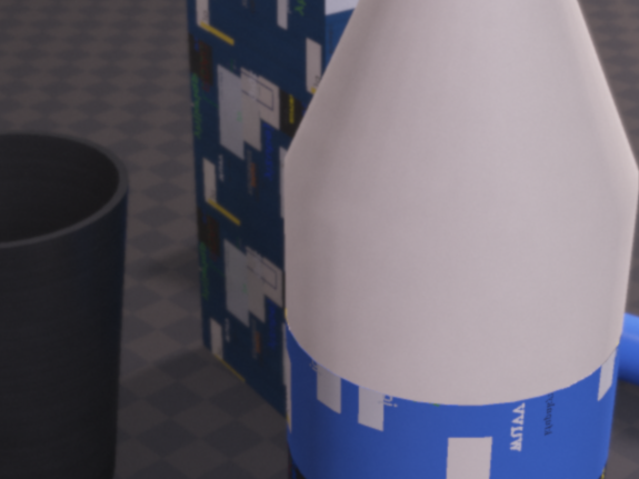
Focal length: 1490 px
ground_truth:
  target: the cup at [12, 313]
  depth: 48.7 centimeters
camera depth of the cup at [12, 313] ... 48.7 centimeters
